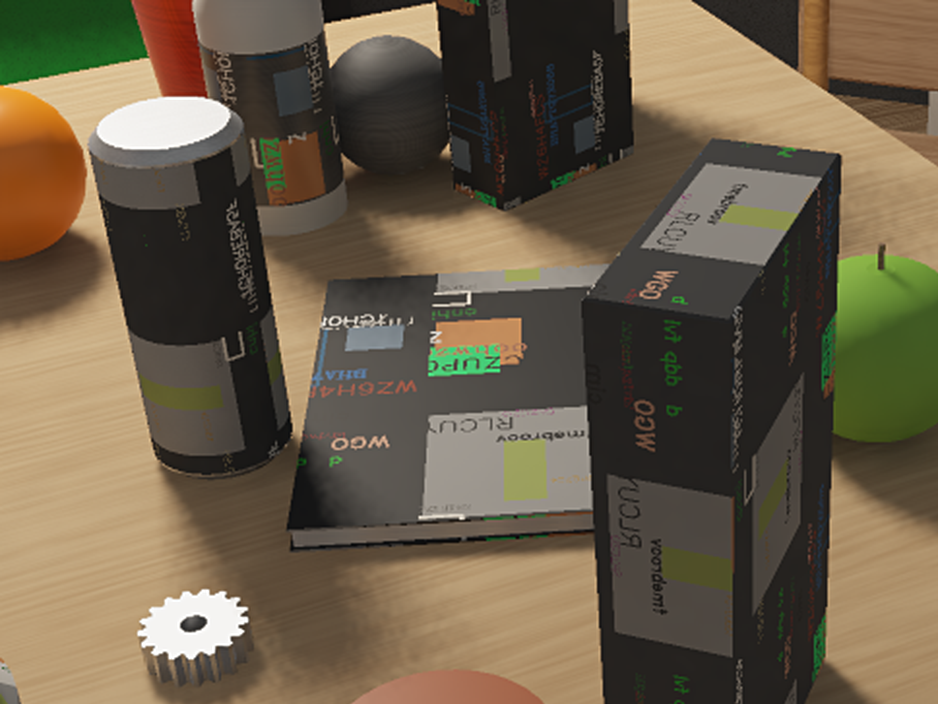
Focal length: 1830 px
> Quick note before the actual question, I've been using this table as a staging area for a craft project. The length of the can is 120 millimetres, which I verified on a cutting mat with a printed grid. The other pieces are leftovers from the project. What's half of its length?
60 millimetres.
